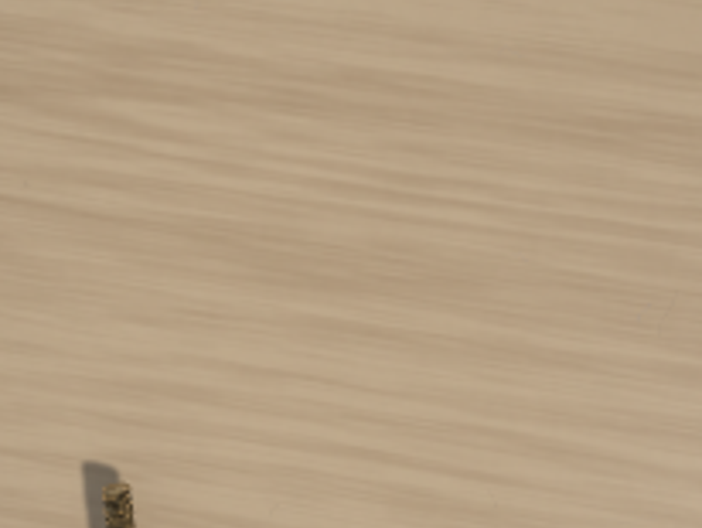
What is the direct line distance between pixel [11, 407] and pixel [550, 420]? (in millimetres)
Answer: Somewhere around 106 millimeters.
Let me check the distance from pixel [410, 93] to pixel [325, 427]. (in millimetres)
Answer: ~67 millimeters
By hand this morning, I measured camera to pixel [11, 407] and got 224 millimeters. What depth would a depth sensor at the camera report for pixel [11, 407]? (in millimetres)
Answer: You said it's 224 millimeters.
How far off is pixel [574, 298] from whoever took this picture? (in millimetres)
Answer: That's 224 millimeters.
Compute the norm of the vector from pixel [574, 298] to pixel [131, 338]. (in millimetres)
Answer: 86 millimeters
